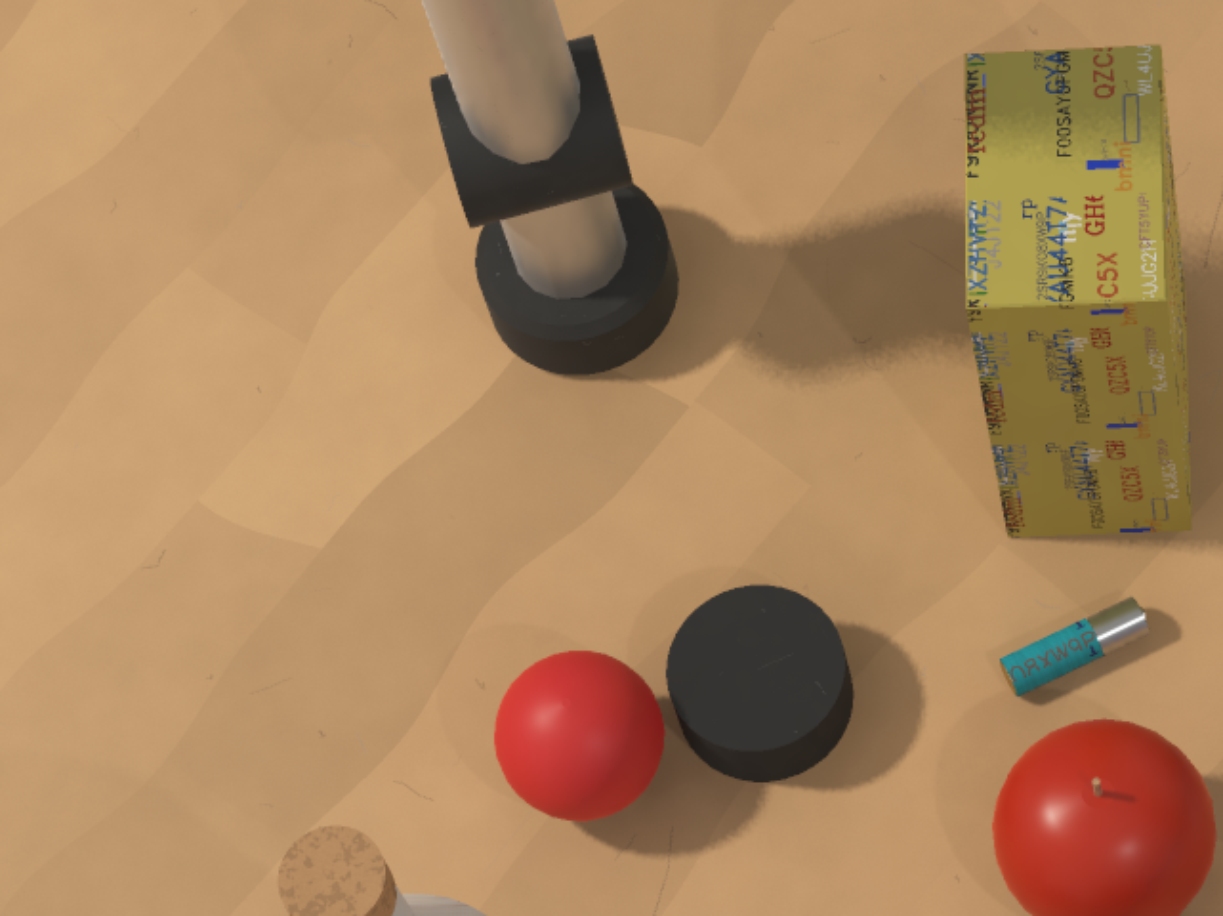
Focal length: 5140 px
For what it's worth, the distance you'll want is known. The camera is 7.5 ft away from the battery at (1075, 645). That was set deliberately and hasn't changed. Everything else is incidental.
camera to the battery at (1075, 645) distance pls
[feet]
7.5 ft
